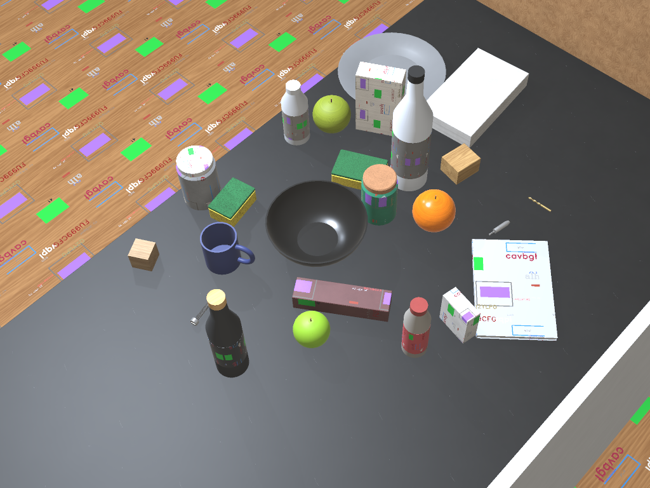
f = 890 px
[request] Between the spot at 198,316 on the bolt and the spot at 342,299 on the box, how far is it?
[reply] 0.27 m
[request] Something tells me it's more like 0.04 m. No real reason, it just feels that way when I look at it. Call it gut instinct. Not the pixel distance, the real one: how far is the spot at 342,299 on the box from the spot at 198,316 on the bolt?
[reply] 0.27 m
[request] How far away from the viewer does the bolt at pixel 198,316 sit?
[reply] 1.66 m
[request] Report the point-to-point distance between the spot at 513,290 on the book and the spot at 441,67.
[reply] 0.58 m
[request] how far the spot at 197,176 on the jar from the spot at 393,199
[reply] 0.38 m
